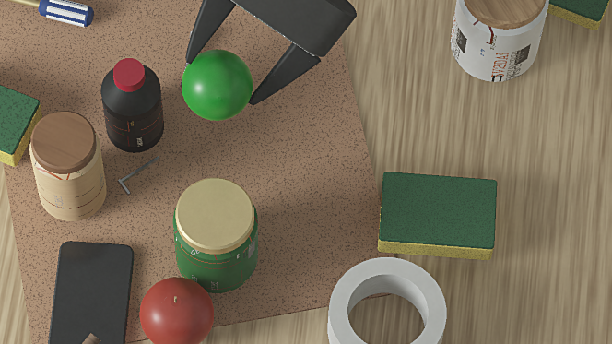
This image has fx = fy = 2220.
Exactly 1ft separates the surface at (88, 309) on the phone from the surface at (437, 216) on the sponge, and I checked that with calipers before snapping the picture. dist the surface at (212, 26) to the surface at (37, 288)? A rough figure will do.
1ft
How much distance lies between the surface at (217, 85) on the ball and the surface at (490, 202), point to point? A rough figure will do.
1ft
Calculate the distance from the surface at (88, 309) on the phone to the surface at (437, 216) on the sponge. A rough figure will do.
1ft
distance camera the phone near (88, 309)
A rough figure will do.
6ft
